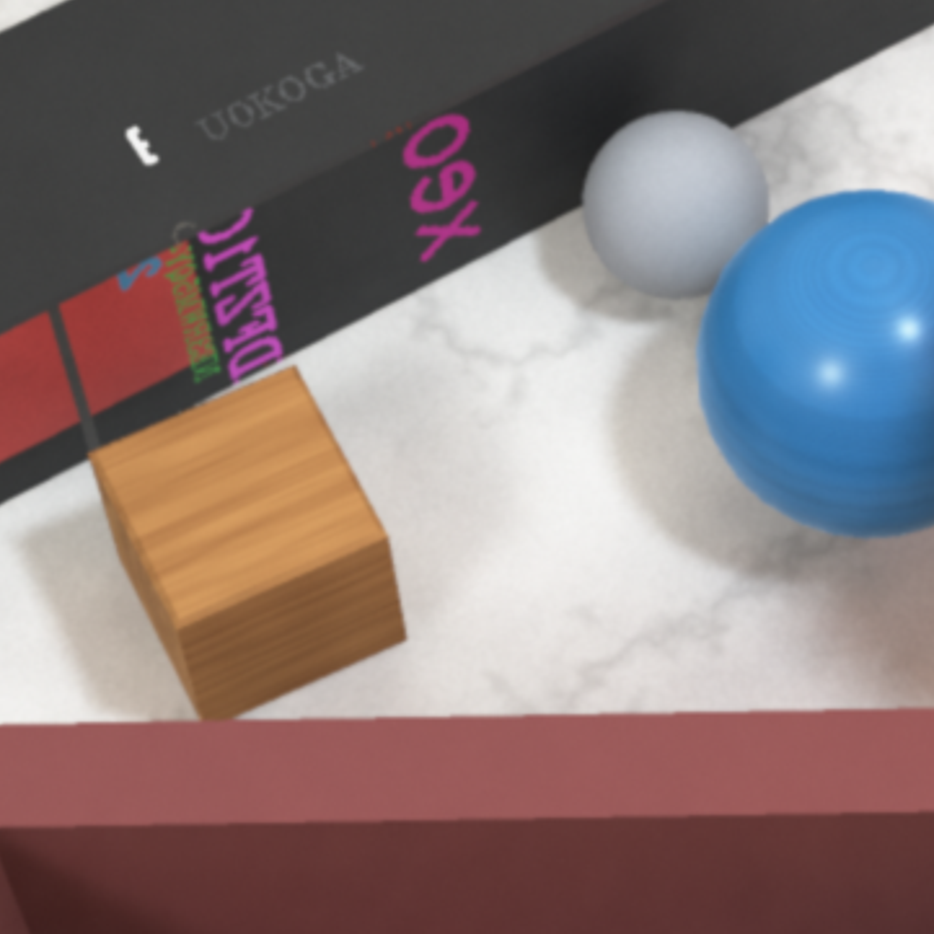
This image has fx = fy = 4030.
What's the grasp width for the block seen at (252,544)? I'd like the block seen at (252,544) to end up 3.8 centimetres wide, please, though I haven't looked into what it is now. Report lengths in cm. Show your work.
Depth: about 51.9 cm
Edge pixels: (139, 595), (363, 495)
Apparent size = sqrt((363 - 139)^2 + (595 - 495)^2) = 245 px
Physical size = depth * apparent size / focal length = 51.9 * 245 / 4030 = 3.2 cm
